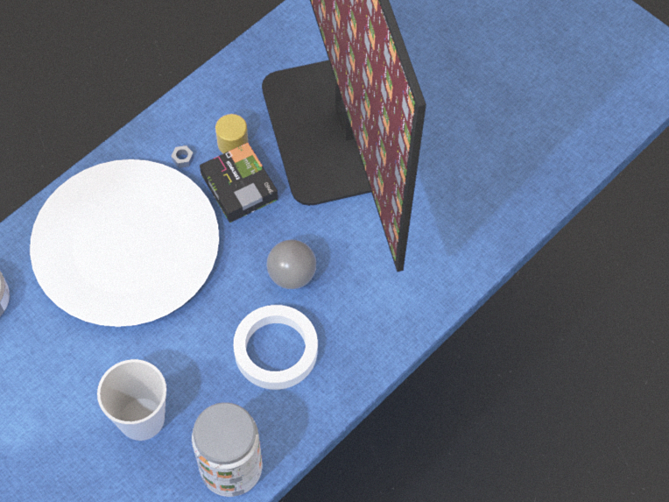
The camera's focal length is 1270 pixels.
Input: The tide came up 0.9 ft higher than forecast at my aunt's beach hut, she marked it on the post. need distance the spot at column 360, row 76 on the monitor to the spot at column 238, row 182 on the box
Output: 1 ft
